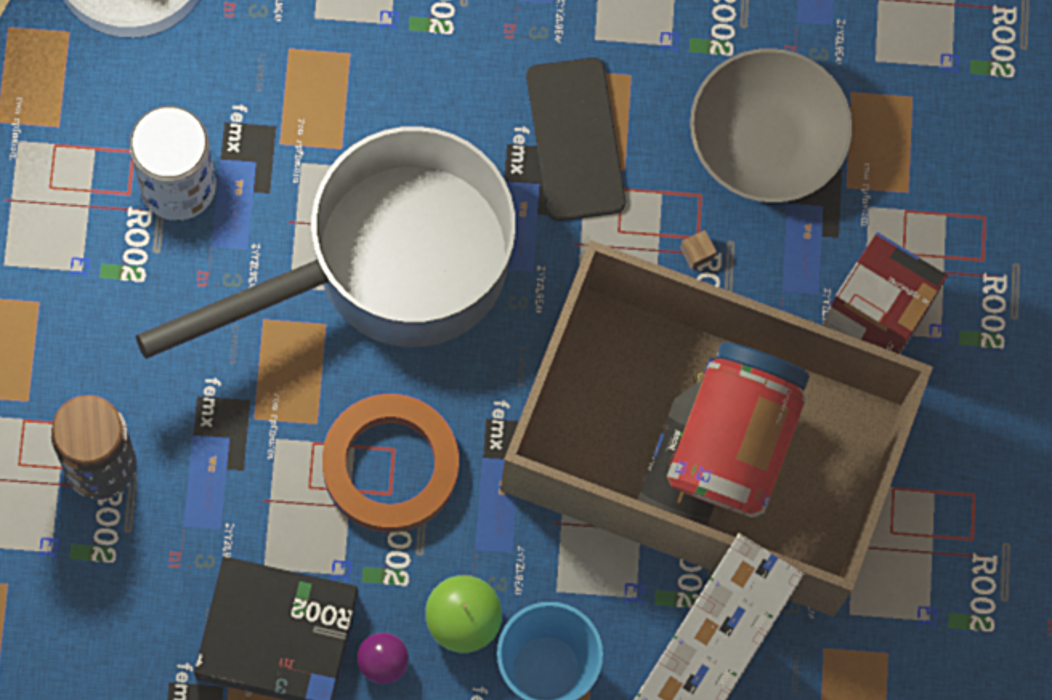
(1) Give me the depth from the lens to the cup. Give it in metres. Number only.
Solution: 2.81
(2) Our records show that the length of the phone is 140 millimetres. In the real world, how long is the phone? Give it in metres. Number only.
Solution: 0.14
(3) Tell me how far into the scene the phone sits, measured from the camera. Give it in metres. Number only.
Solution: 2.89
